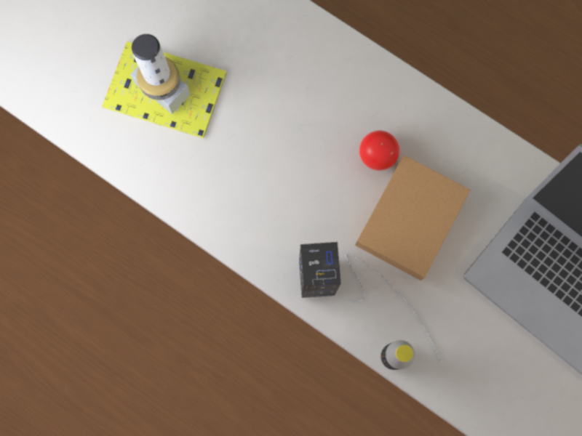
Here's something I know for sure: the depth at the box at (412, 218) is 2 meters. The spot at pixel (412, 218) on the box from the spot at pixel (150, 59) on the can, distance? Around 0.74 meters
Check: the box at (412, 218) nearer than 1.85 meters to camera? Nope
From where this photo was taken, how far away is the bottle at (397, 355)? Around 1.79 meters
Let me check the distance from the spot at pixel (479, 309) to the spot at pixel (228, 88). Around 0.86 meters
